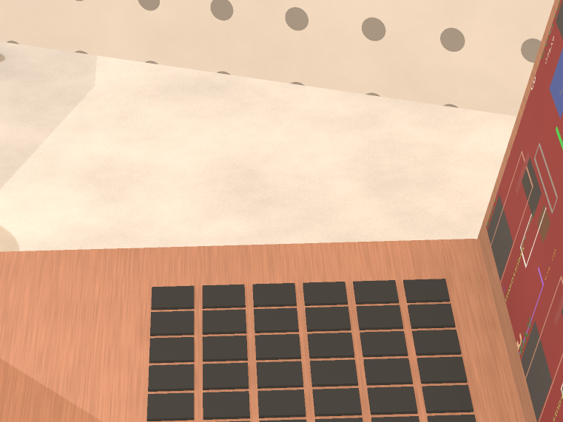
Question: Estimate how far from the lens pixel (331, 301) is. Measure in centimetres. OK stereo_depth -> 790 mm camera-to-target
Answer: 79 centimetres

